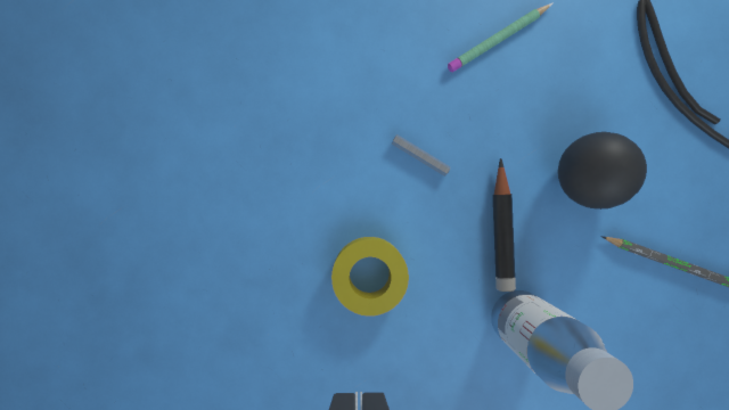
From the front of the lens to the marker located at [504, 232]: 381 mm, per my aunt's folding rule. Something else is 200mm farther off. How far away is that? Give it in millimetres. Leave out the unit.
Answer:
581
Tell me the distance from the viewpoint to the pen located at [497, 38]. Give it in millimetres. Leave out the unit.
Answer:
382
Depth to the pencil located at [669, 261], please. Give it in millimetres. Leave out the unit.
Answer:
395
